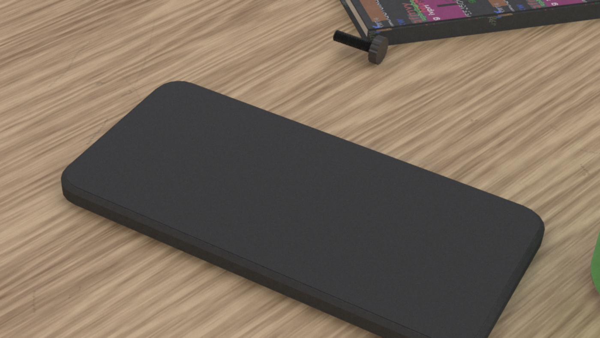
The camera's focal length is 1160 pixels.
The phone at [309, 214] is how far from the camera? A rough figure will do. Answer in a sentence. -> Its depth is about 16in.
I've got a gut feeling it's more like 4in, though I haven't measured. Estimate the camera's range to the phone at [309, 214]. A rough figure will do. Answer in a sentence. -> It's 16in away.
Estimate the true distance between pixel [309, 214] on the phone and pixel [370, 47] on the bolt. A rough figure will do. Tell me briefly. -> About 4in apart.
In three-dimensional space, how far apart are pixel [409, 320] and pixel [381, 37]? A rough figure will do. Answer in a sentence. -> They're about 6in apart.
